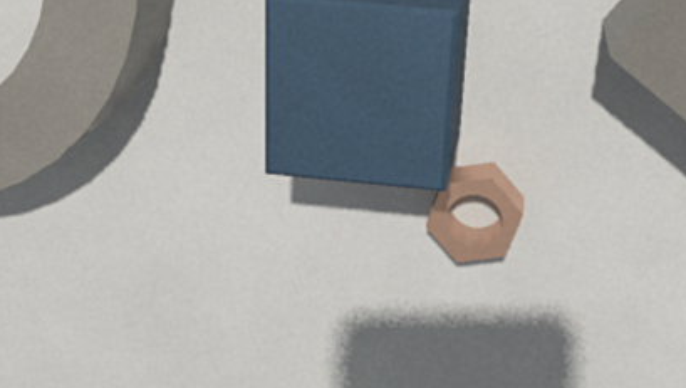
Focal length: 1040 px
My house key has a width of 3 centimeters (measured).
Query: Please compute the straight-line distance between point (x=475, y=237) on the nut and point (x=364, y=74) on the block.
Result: 6 centimeters.
